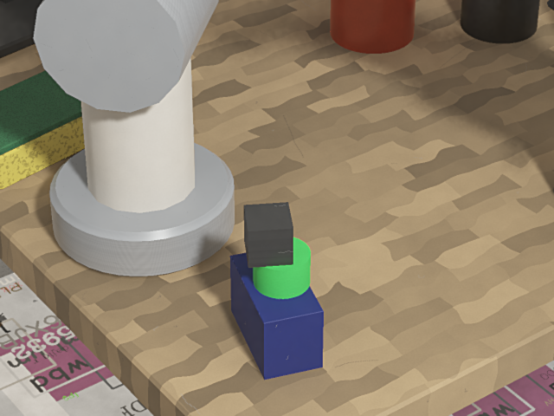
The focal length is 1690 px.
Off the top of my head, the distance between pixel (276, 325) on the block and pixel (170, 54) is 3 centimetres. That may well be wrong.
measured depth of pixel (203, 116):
121 centimetres
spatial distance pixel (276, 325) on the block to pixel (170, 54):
17 centimetres
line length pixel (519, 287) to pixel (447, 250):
6 centimetres
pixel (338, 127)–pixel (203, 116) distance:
10 centimetres
